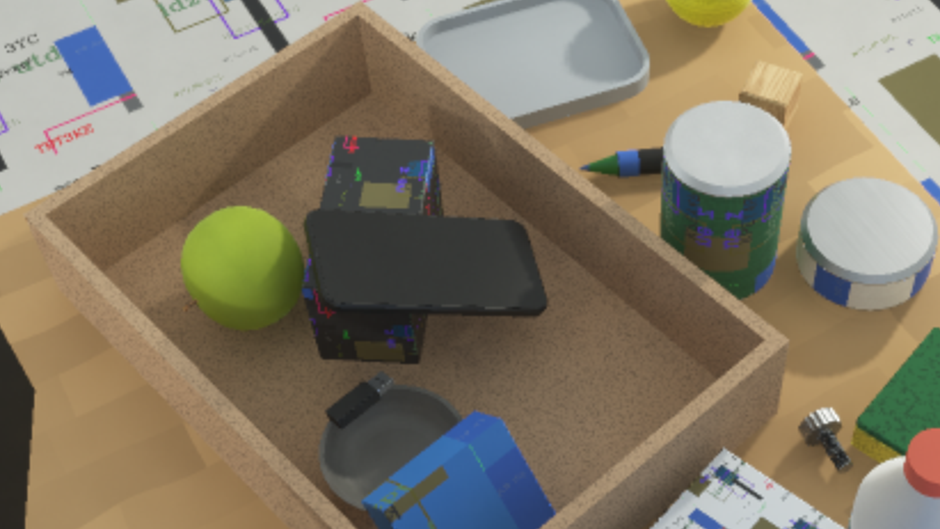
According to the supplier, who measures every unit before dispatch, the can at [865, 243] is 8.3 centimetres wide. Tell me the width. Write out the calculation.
Physical size = 8.3 cm (your figure)
There's nothing to calculate: the width is 8.3 cm.
